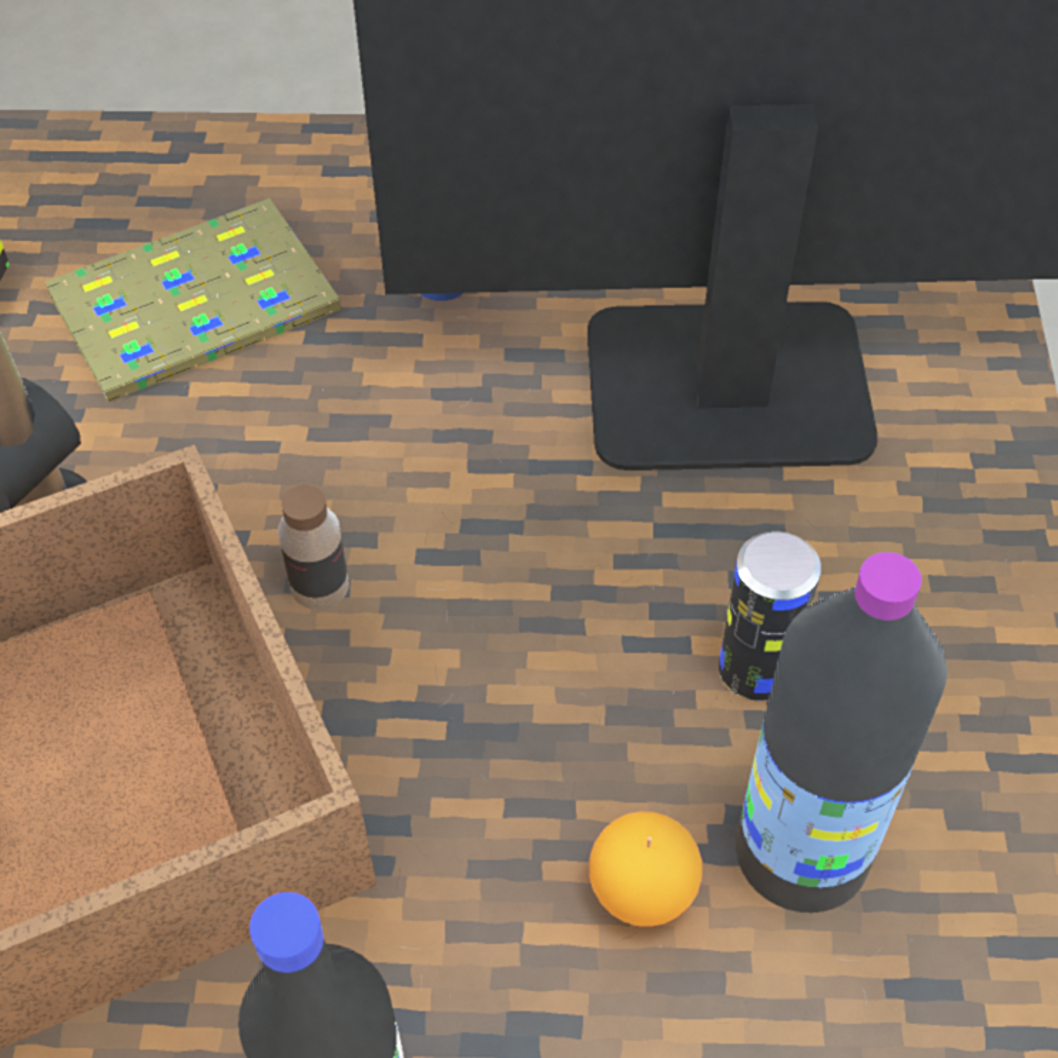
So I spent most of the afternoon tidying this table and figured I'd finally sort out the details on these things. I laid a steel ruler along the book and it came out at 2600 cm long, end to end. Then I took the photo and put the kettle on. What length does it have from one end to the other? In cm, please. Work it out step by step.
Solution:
2600 cm can't be right, so I'll go by the picture.
Distance ≈ 130.6 cm
Endpoints: (75, 342), (306, 251)
Span in pixels = √((306 − 75)² + (342 − 251)²) = 248 px
Focal length ≈ 1570 px
Physical span = distance × span in pixels / focal length = 130.6 × 248 / 1570 = 20.6 cm
